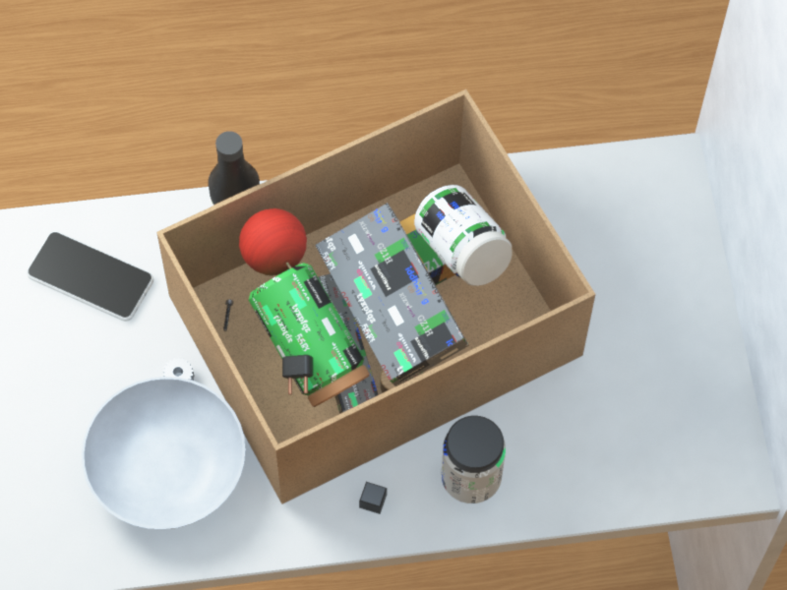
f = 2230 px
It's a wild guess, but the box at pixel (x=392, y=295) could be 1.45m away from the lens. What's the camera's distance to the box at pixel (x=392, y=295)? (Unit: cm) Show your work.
Real size ~ 9.8 cm
Edge pixels: (354, 316), (428, 274)
Apparent size = sqrt((428 - 354)**2 + (316 - 274)**2) = 85 px
Depth = focal length * real size / apparent size = 2230 * 9.8 / 85 = 257.1 cm
